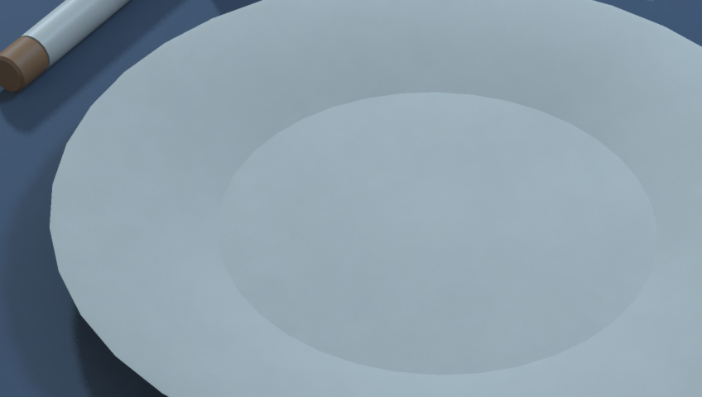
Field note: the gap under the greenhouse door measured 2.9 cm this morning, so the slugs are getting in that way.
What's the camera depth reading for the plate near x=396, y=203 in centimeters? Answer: 73.1
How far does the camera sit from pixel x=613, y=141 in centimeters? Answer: 75.4
